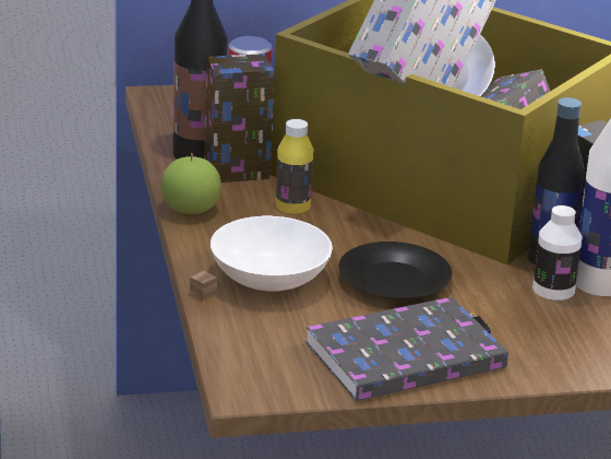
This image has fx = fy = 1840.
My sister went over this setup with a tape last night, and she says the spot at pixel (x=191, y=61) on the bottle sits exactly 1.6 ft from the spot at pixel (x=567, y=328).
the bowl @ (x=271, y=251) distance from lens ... 5.8 ft.
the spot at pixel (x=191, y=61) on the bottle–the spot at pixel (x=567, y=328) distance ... 1.6 ft.
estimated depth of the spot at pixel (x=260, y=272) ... 5.7 ft.
